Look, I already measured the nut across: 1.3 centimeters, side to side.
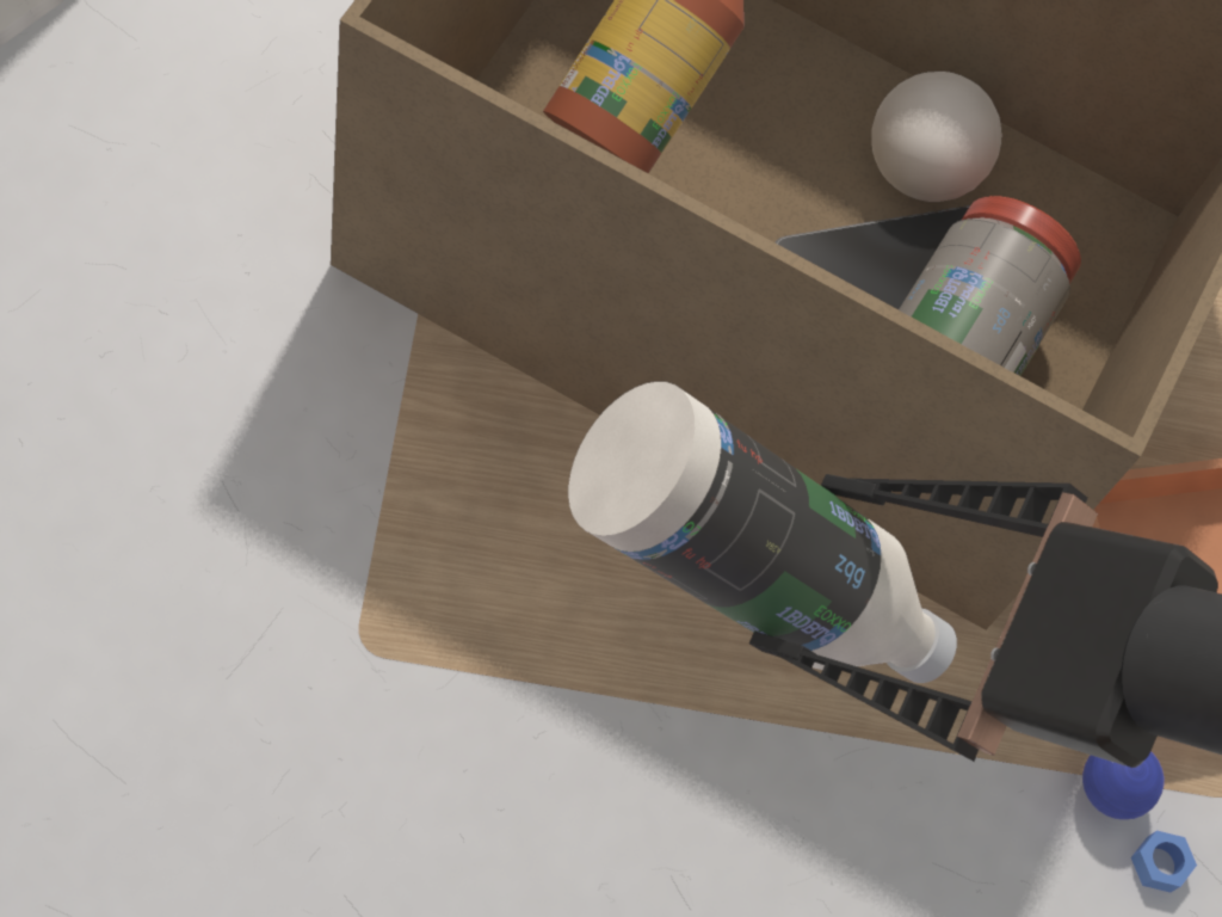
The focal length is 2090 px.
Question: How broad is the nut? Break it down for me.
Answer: Real span: about 1.3 cm (your figure)
No estimate is needed, so the answer is 1.3 cm.
